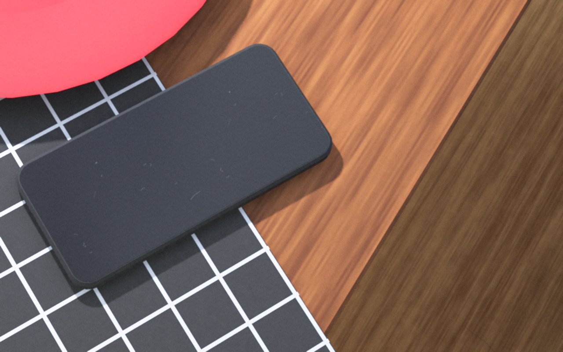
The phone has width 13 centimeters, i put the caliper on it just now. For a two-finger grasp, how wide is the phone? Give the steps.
Physical size ≈ 13.0 cm (from the question)
There's nothing to calculate: the width is 13.0 cm.
